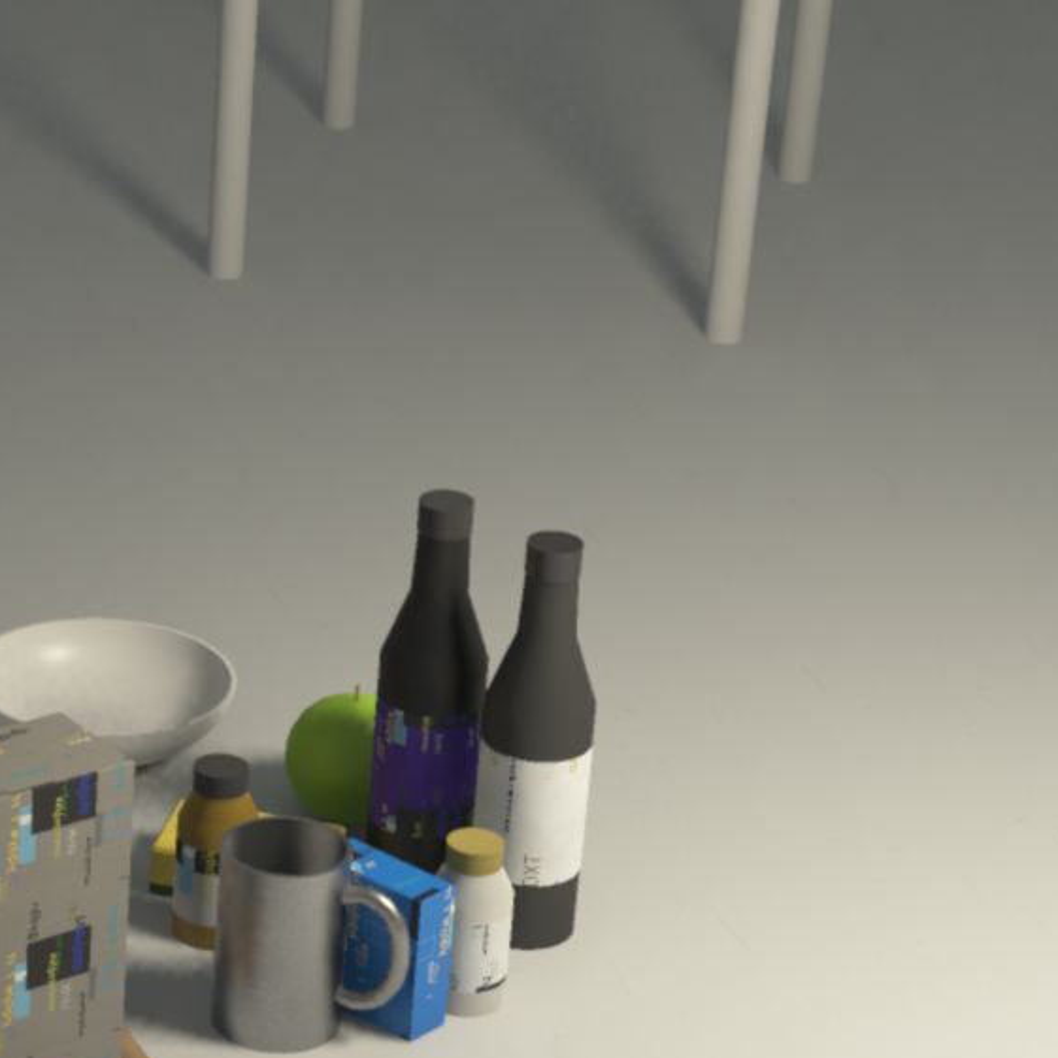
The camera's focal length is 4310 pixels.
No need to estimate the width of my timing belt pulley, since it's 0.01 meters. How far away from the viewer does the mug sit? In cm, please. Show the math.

True size ≈ 9.9 cm
Opposite edges: (215, 931), (407, 942)
Apparent size = √((407 - 215)² + (942 - 931)²) = 192 px
Distance = focal length × true size / apparent size = 4310 × 9.9 / 192 = 222.2 cm
